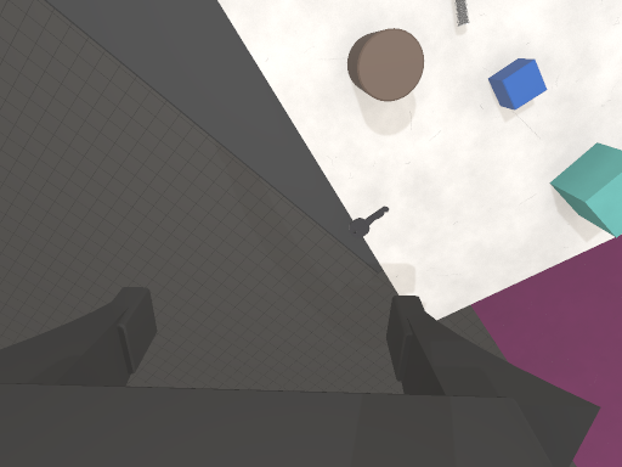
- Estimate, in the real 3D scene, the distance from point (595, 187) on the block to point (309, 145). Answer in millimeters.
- 258 millimeters
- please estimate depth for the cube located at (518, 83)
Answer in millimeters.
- 318 millimeters
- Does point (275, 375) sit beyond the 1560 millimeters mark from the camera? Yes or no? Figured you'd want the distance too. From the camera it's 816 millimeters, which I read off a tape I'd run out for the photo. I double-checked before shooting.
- No
